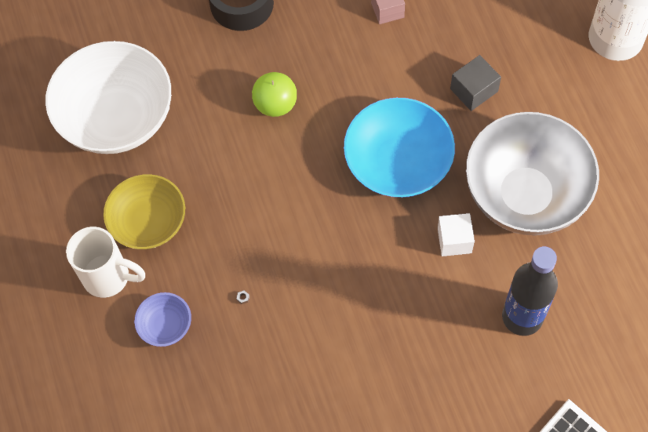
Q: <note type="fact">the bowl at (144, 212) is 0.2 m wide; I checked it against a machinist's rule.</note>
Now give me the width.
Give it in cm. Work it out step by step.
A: Physical size = 20.0 cm (from the question)
Answer: 20.0 cm
